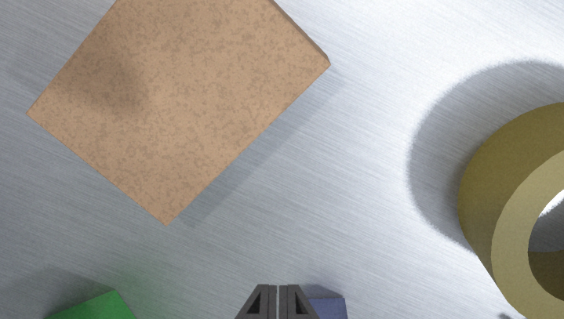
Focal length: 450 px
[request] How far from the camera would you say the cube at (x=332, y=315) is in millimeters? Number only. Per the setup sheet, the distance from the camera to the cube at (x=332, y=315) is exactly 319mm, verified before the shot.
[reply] 319
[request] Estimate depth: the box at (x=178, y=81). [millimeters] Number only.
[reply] 243
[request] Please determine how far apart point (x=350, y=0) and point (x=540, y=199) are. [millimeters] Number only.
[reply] 152
